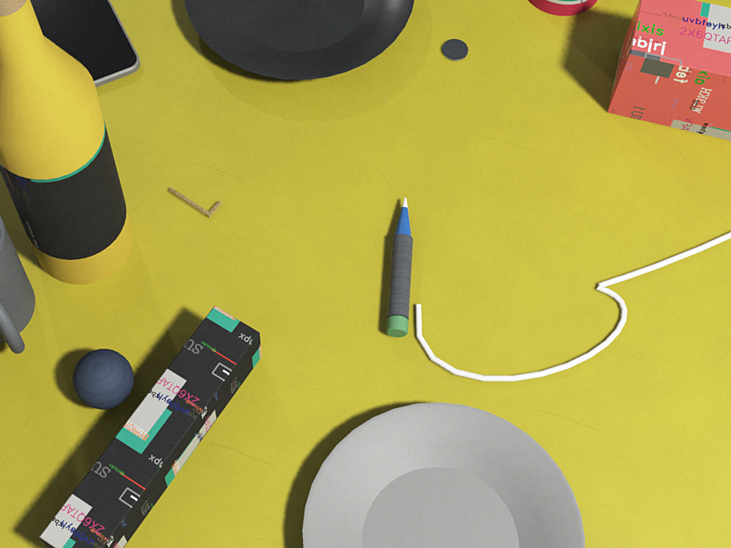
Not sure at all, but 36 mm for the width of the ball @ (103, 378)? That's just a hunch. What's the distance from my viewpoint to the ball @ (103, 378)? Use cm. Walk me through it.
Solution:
Real size: about 4.2 cm
Opposite edges: (73, 378), (133, 378)
Size in pixels = 133 - 73 = 60 px
Focal length: about 1210 px
Depth = focal length * real size / size in pixels = 1210 * 4.2 / 60 = 84.7 cm
